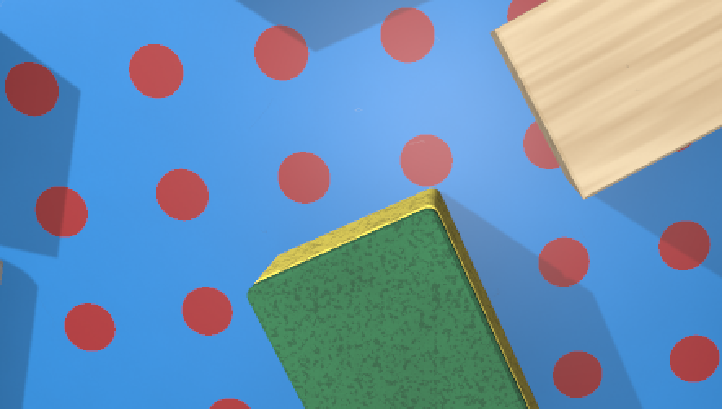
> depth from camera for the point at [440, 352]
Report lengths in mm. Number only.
218
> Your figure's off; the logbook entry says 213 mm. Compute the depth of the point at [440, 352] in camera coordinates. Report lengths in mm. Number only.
213
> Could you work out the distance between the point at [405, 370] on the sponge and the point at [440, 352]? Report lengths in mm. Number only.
11
